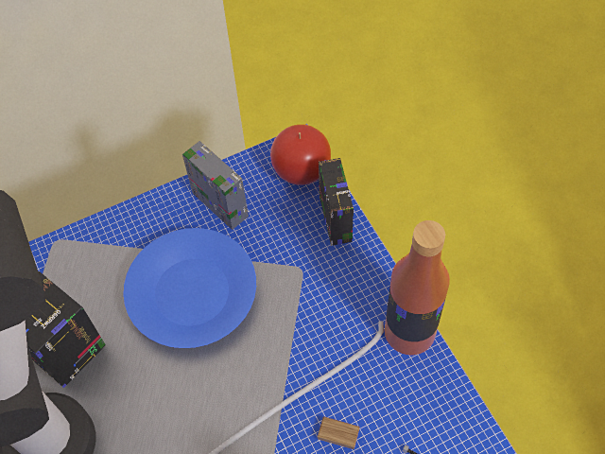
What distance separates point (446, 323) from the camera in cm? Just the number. 165.4
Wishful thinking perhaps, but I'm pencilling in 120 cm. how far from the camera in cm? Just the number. 165.4
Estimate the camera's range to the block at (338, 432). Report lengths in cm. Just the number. 92.6
